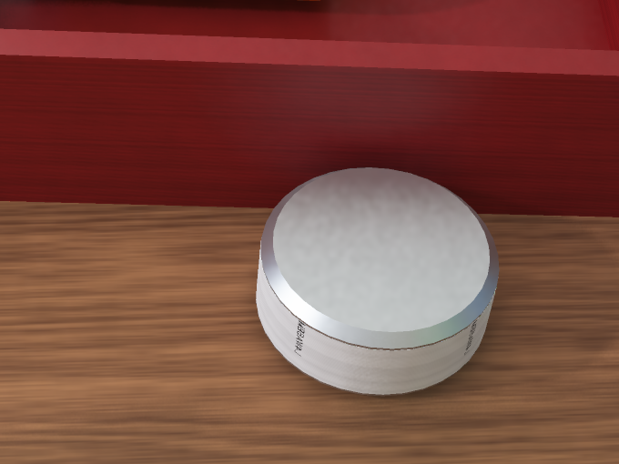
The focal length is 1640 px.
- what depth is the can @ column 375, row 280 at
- 56.6 cm
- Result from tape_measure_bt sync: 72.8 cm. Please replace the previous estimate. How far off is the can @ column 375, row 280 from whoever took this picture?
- 72.8 cm
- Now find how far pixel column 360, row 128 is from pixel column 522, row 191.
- 9.5 cm
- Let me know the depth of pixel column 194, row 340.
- 75.4 cm
